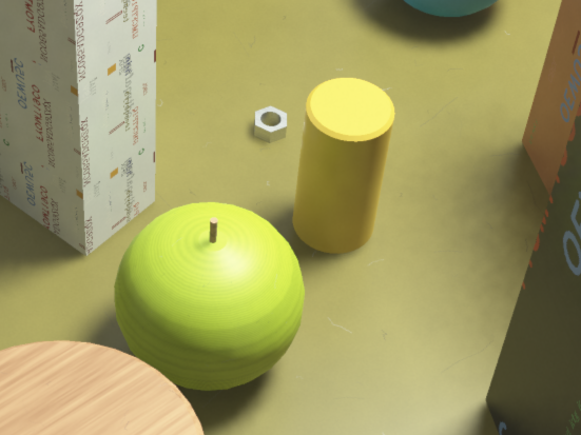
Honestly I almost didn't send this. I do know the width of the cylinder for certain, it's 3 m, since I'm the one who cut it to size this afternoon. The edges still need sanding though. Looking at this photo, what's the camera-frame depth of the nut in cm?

Approx. 60.6 centimeters.

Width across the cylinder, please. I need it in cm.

I think there's been a mix-up: it looks like 3 centimeters, not 3 m.

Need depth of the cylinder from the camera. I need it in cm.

Approx. 52.8 centimeters.

